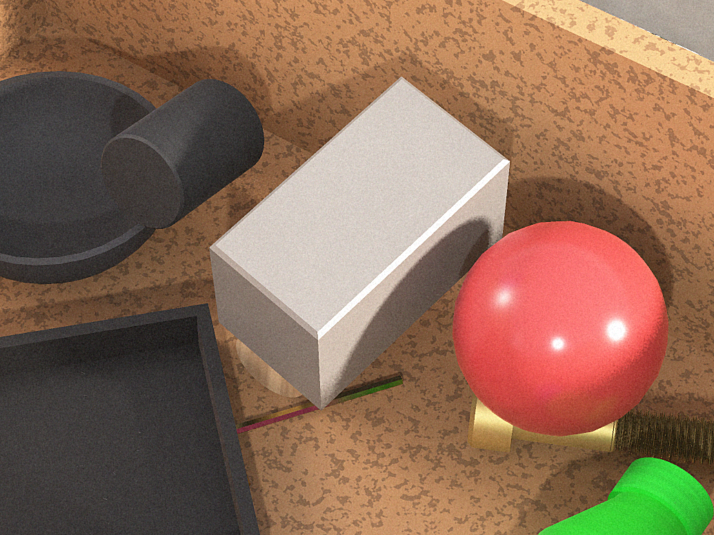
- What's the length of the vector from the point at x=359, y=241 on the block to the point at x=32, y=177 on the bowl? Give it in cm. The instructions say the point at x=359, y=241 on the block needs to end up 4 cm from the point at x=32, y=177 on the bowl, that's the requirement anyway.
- 16.8 cm
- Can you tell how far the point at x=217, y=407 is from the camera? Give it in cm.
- 72.8 cm
